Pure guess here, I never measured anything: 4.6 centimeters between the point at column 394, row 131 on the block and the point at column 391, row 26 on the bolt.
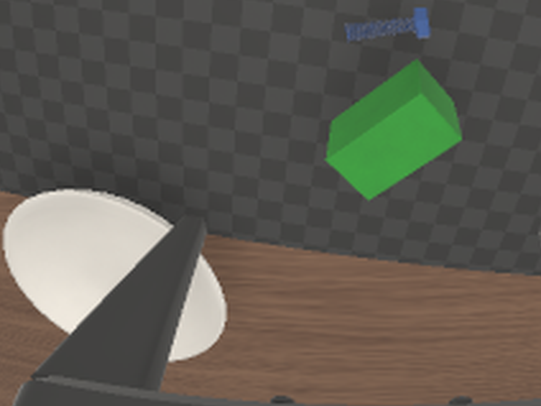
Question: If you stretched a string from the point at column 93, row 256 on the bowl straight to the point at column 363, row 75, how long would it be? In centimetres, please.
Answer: 26.7

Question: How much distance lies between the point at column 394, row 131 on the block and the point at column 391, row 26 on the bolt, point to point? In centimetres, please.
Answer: 5.6

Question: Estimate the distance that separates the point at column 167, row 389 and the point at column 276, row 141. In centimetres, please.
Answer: 34.1

